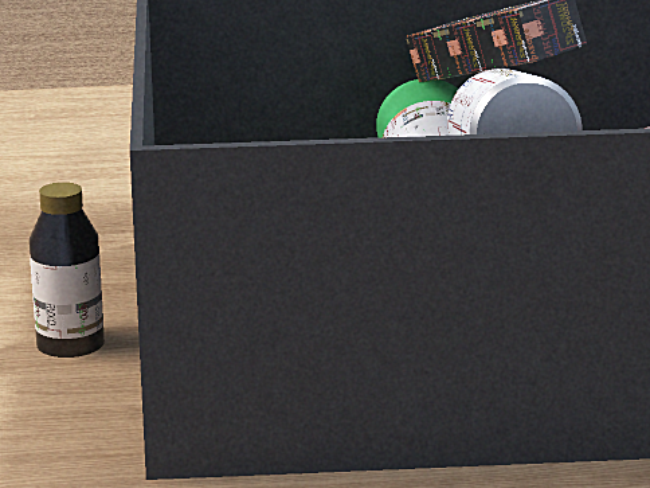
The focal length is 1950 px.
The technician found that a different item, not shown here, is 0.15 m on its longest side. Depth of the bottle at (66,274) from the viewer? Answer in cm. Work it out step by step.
Real size ≈ 12.5 cm
Edge pixels: (59, 183), (71, 356)
Size in the image = sqrt((71 - 59)^2 + (356 - 183)^2) = 173 px
Depth = focal length * real size / size in the image = 1950 * 12.5 / 173 = 140.9 cm
